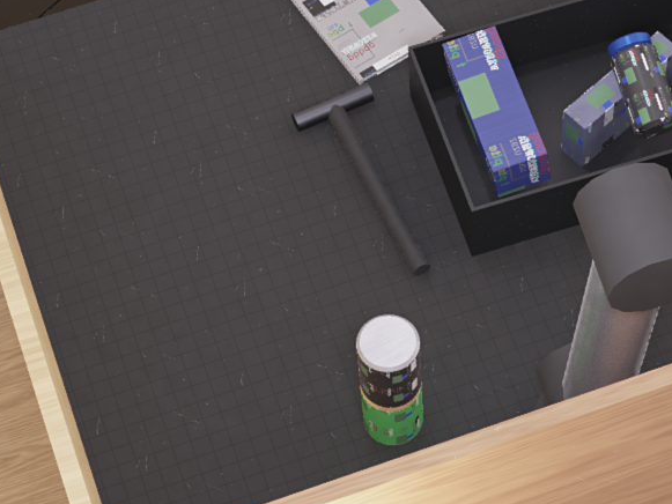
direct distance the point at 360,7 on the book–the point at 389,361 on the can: 2.2 ft
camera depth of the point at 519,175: 9.5 ft
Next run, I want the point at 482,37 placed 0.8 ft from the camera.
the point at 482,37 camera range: 9.7 ft
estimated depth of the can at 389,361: 8.7 ft
